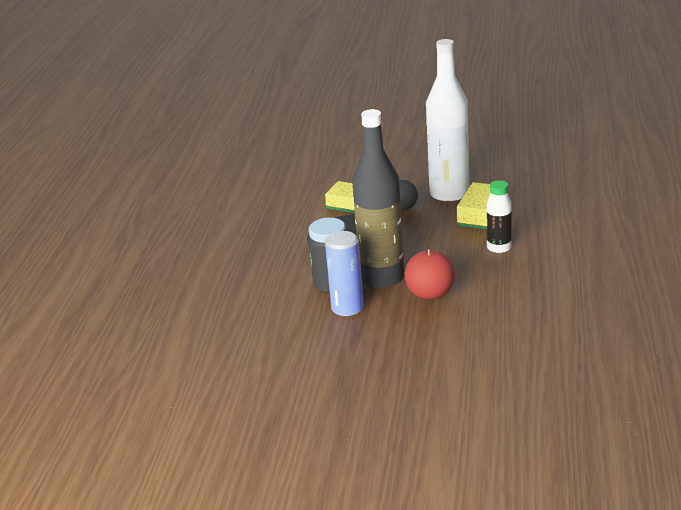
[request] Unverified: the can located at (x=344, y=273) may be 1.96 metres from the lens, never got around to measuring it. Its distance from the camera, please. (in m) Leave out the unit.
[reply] 1.74
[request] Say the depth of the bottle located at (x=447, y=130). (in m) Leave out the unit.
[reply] 2.01
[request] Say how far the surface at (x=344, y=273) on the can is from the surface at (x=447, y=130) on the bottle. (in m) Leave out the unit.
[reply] 0.42
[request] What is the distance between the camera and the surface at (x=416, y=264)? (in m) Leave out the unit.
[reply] 1.78
